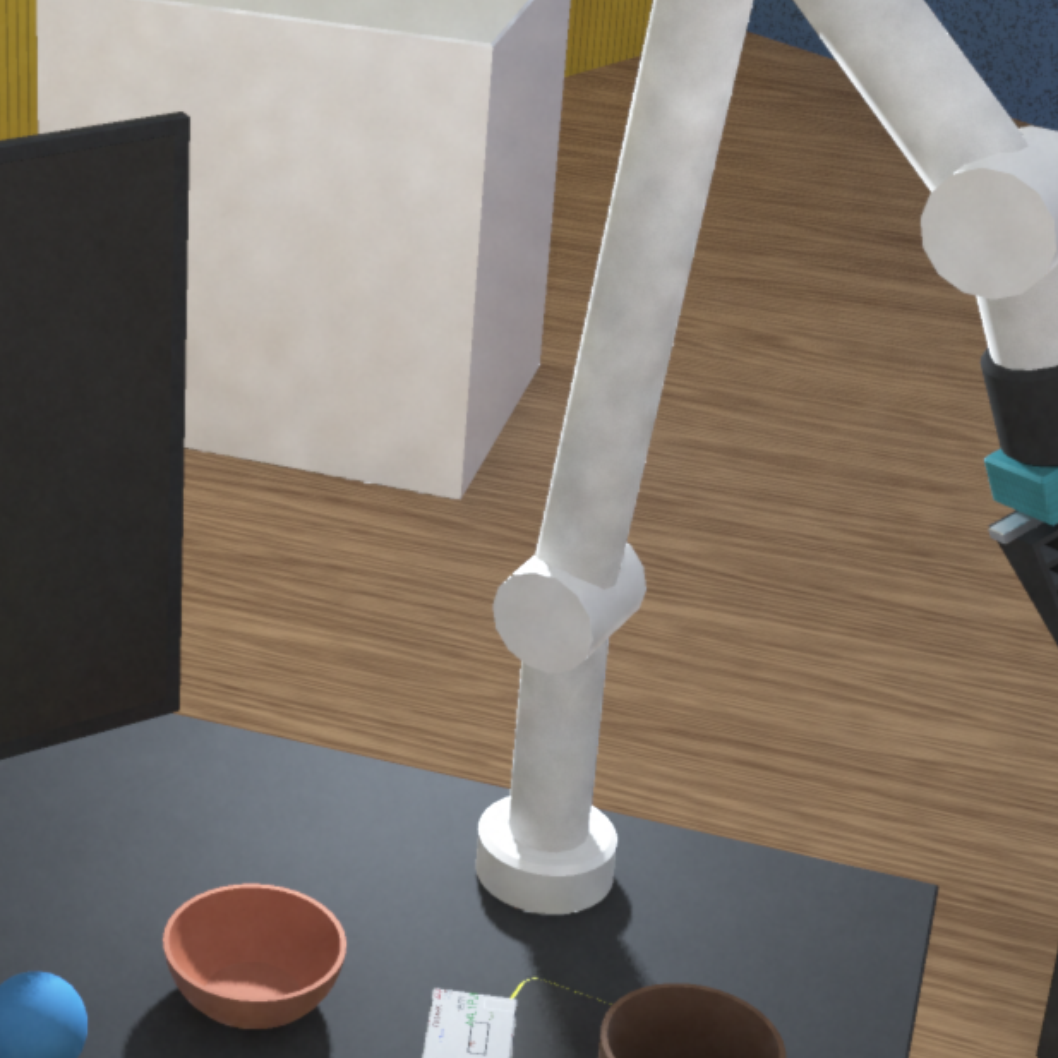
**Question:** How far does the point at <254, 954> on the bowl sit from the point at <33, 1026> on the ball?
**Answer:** Around 17 centimetres, point to point.

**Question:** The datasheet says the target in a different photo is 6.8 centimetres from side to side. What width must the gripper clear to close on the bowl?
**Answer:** The bowl: about 10 centimetres.

